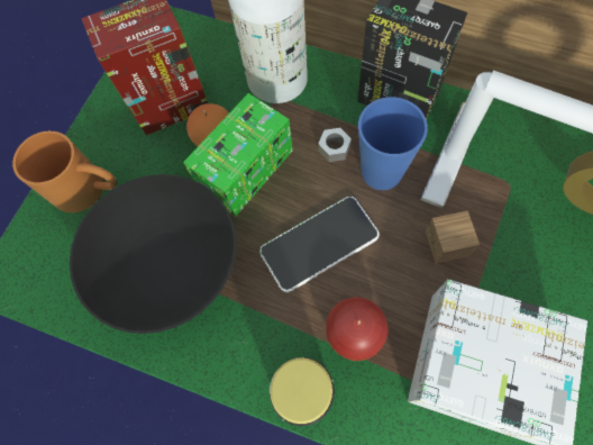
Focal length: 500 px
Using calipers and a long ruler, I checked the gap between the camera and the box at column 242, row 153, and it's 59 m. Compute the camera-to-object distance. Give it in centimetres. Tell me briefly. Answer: Roughly 59.2 centimetres. The 59 m figure must have the wrong number or unit.
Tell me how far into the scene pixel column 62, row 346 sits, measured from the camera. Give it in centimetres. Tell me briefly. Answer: Approximately 154.2 centimetres.
